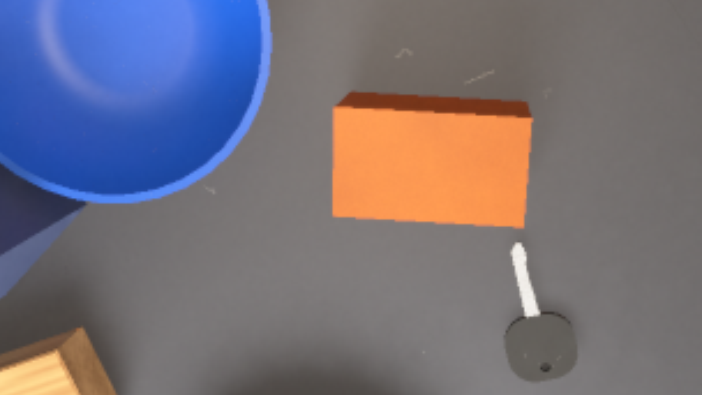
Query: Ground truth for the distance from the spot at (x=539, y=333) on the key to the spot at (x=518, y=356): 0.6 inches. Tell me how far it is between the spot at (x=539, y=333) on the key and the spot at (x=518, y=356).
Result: 0.6 inches
